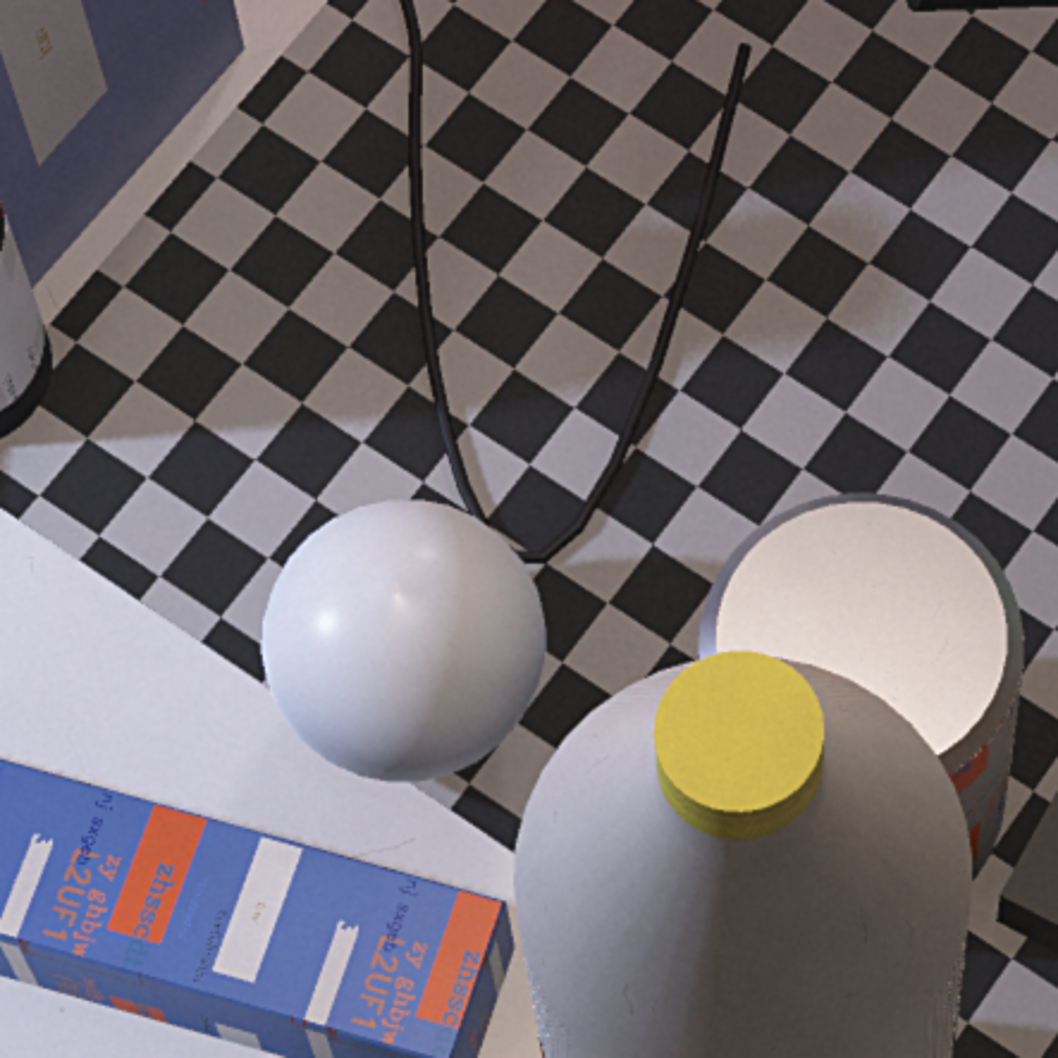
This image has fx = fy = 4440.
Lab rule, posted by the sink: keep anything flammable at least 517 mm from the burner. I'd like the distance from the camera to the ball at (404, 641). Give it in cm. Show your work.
True span ≈ 6.7 cm
Edge pixels: (303, 740), (503, 541)
Span in the image = sqrt((503 - 303)^2 + (740 - 541)^2) = 282 px
Distance = focal length * true span / span in the image = 4440 * 6.7 / 282 = 105.5 cm
